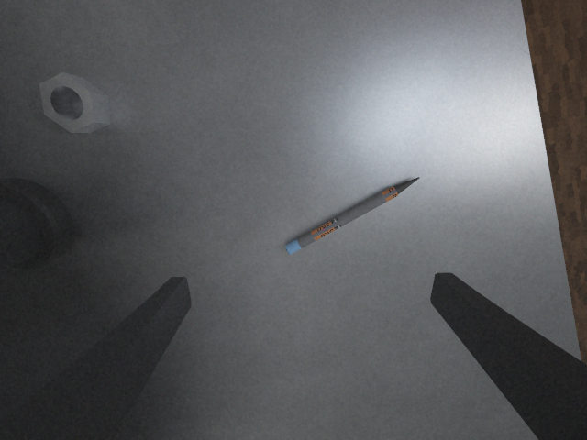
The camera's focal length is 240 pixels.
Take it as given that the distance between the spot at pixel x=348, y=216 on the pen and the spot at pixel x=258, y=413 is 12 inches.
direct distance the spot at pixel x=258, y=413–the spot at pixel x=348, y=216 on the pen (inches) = 12
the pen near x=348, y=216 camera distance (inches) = 9.2
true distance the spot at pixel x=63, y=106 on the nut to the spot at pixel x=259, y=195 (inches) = 6.9
